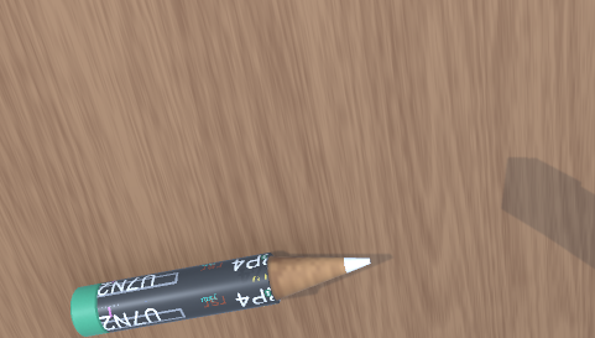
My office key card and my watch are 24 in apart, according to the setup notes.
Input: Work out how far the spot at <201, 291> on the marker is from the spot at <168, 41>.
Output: 3.6 in
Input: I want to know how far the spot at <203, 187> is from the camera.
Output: 11.4 in
